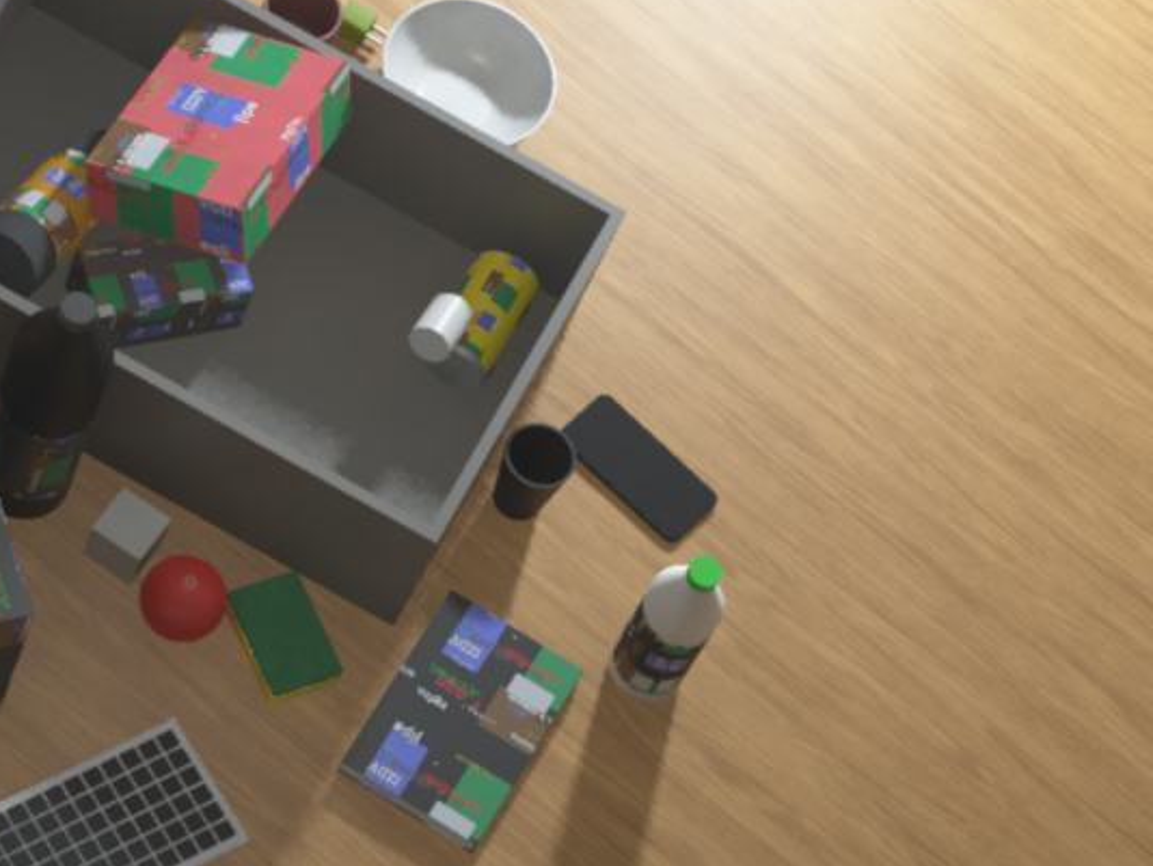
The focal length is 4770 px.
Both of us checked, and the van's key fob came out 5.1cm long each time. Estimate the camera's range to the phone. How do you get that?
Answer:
Real size ≈ 14.8 cm
Edge pixels: (579, 413), (696, 522)
Apparent size = √((696 − 579)² + (522 − 413)²) = 160 px
Depth = focal length × real size ÷ apparent size = 4770 × 14.8 ÷ 160 = 441.2 cm
